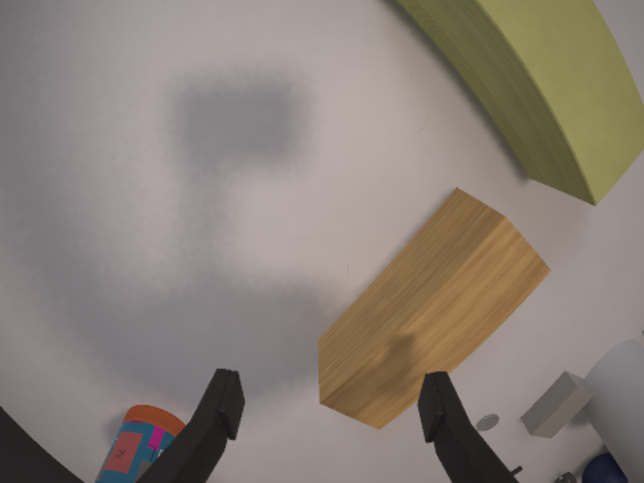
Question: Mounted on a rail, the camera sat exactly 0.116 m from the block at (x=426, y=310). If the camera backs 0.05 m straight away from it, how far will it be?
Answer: 0.166 m

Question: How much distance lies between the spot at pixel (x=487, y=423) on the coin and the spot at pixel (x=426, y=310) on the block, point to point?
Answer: Roughly 0.165 m

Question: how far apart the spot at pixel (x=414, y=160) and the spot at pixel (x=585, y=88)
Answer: Roughly 0.077 m

